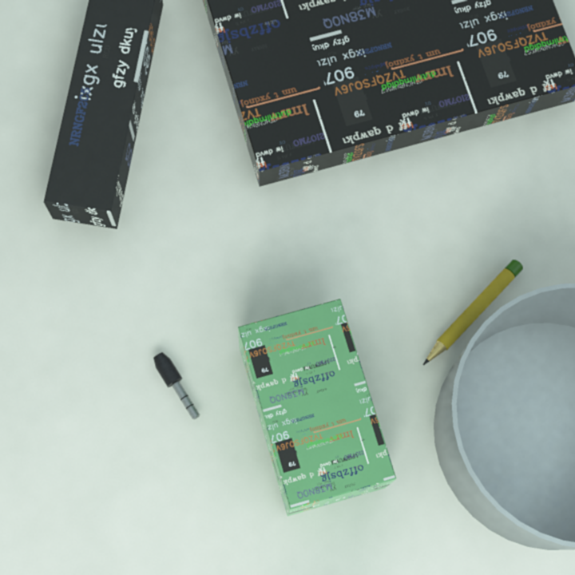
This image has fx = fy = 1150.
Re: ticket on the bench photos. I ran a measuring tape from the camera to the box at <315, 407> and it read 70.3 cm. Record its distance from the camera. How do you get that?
Depth = 70.3 cm (as stated)
So the depth is 70.3 cm.
